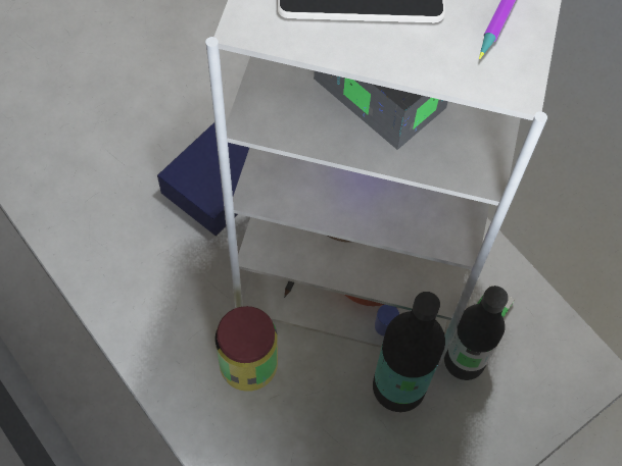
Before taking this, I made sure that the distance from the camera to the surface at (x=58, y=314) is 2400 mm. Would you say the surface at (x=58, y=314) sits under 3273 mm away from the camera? Yes
